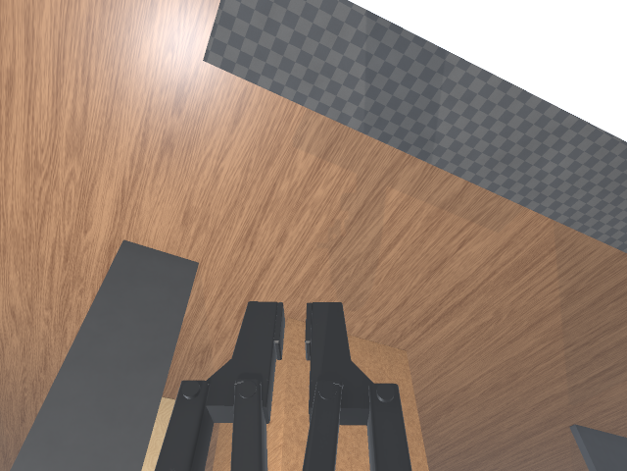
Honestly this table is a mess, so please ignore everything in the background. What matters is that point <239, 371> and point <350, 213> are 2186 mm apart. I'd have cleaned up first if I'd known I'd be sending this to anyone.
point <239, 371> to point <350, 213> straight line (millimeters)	2186
